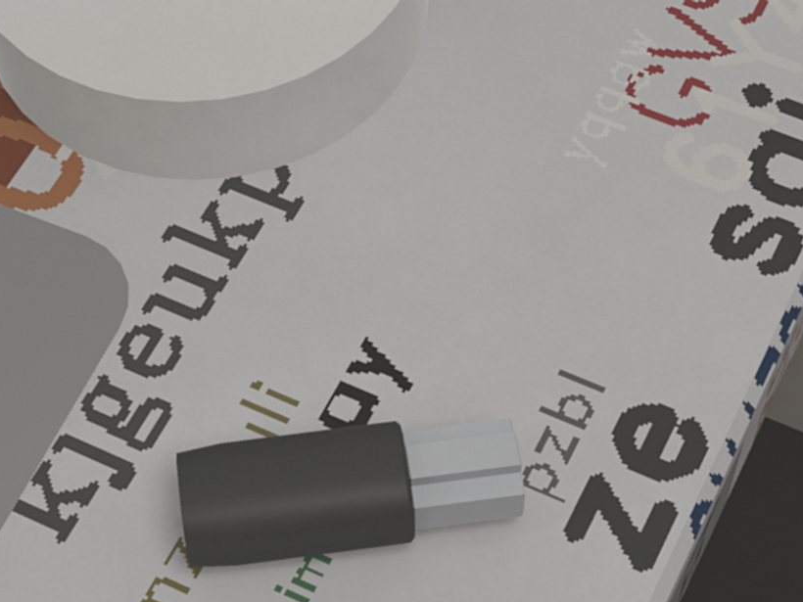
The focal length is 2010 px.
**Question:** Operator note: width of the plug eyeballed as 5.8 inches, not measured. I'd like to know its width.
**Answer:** 0.6 inches

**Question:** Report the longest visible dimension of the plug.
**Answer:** 1.8 inches

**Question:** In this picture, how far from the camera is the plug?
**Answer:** 10.3 inches

